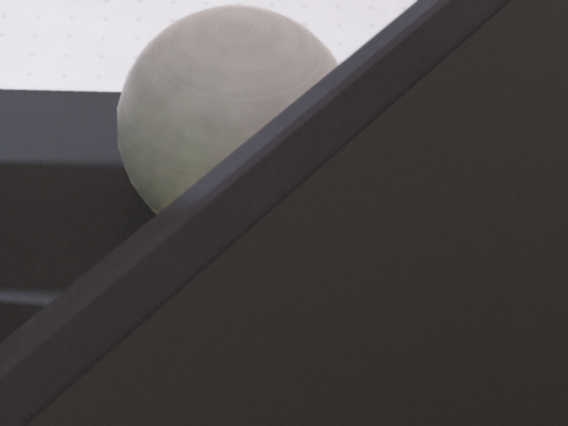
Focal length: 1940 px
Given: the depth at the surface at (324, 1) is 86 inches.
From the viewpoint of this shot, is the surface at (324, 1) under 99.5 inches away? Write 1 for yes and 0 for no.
1
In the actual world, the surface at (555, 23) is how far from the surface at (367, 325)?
3.7 inches
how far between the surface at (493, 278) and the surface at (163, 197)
10 inches
